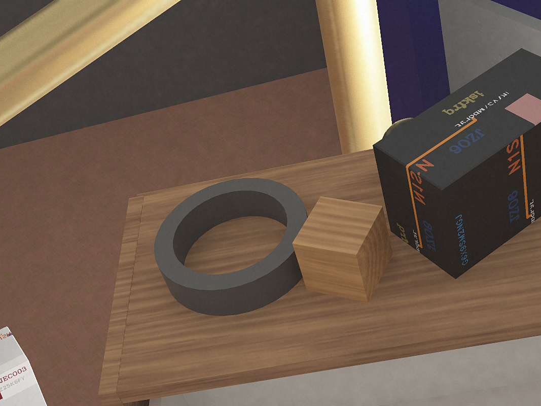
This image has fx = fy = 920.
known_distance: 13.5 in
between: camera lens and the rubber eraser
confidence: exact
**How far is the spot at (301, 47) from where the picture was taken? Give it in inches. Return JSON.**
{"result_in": 124.5}

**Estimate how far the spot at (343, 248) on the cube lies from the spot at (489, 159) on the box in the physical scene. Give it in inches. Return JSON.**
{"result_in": 3.8}

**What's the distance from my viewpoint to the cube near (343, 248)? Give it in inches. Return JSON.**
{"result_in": 20.8}

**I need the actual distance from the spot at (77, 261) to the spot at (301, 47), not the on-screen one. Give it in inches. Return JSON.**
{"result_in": 41.8}

